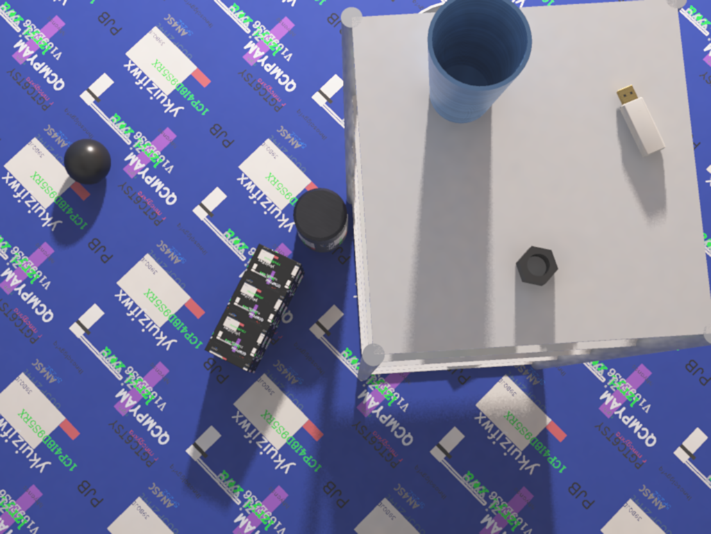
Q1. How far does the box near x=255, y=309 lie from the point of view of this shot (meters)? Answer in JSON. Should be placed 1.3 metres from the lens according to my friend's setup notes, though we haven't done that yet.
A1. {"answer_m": 1.274}

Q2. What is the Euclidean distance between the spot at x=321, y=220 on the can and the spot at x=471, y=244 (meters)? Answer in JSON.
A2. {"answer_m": 0.592}

